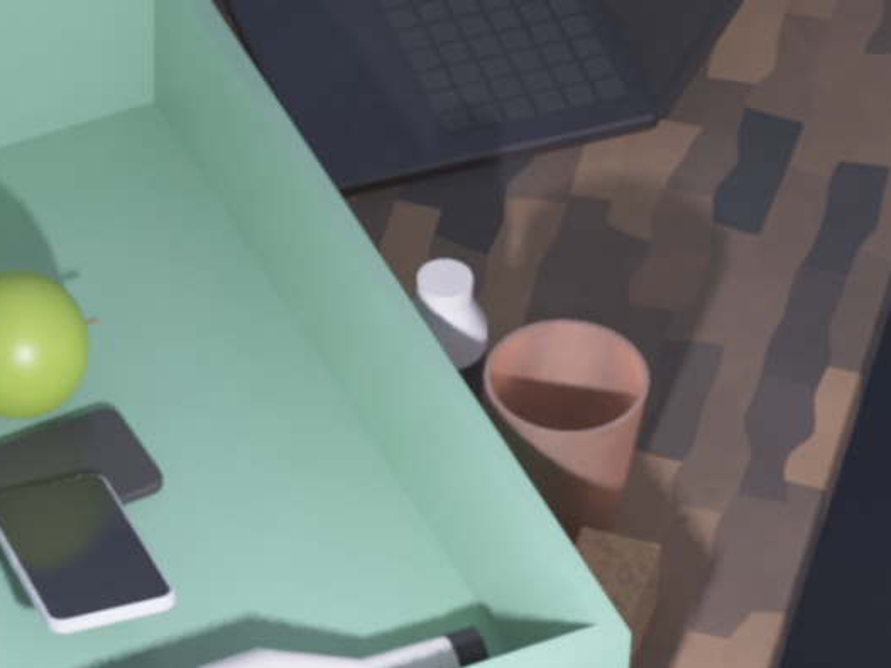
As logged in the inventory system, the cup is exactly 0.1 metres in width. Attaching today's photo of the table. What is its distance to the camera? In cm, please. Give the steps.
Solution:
Physical size ≈ 10.0 cm, as given
Opposite edges: (518, 461), (648, 374)
Apparent size = √((648 − 518)² + (461 − 374)²) = 156 px
Focal length ≈ 6360 px
Depth = focal length × physical size ÷ apparent size = 6360 × 10.0 ÷ 156 = 407.7 cm
